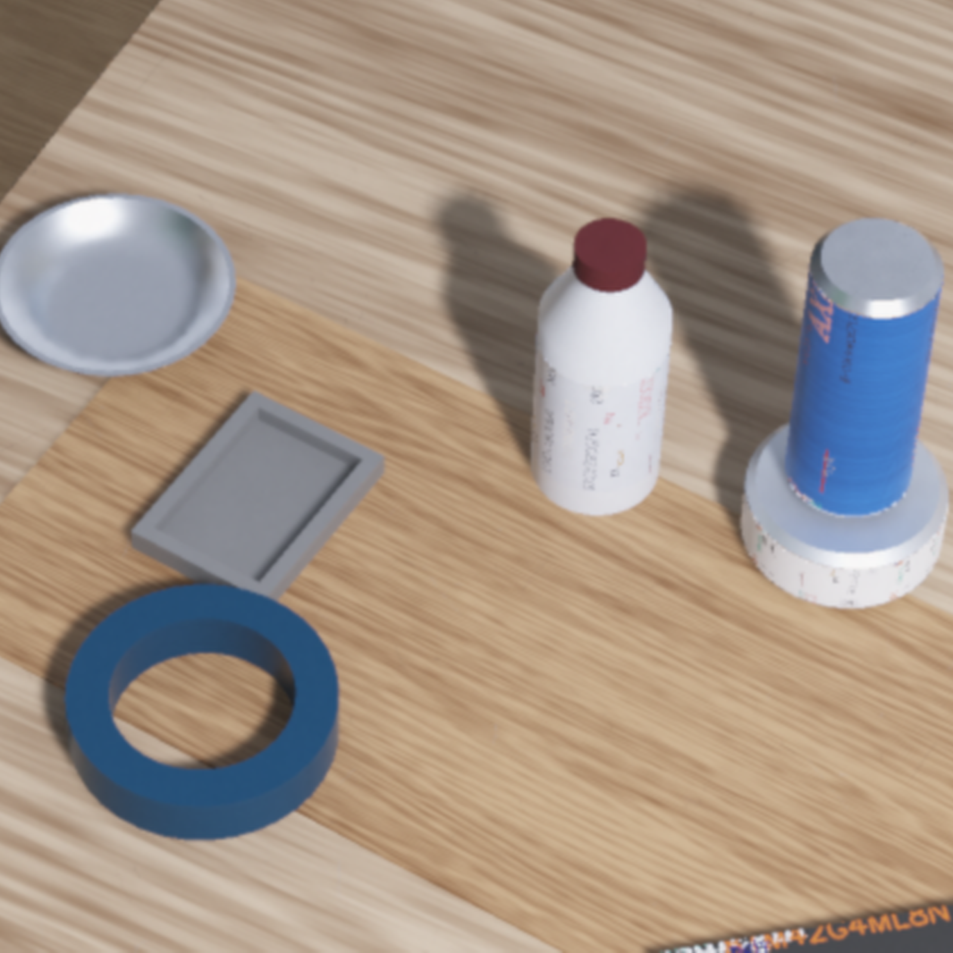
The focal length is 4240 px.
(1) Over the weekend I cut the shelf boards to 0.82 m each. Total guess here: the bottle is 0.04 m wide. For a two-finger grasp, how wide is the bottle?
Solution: 0.05 m
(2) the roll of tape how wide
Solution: 0.11 m
